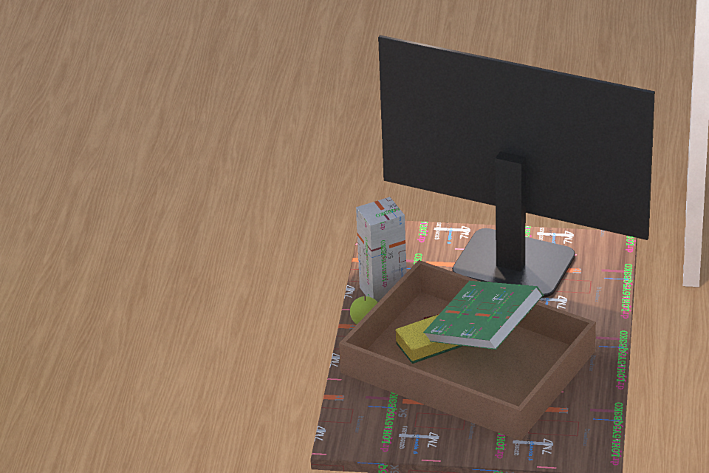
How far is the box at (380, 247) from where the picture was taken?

It's about 5m away.

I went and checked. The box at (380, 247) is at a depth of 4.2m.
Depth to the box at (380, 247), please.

It's 4.2m away.

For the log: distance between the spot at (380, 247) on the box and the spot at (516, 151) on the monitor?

0.28m

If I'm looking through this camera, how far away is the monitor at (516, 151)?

Depth: 4.19m.

